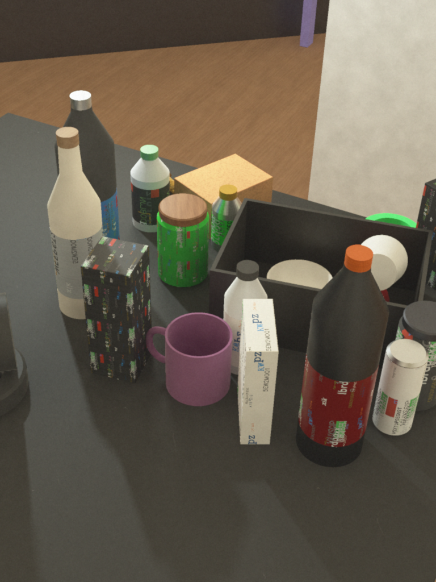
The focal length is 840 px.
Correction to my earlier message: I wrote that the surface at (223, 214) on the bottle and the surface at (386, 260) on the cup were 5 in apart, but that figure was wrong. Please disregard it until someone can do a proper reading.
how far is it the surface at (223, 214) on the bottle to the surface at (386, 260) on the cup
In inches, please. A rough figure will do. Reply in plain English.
13 in
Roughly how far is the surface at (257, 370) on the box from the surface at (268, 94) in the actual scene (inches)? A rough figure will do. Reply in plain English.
Approximately 124 in.
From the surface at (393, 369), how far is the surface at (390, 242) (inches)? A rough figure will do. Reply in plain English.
~10 in
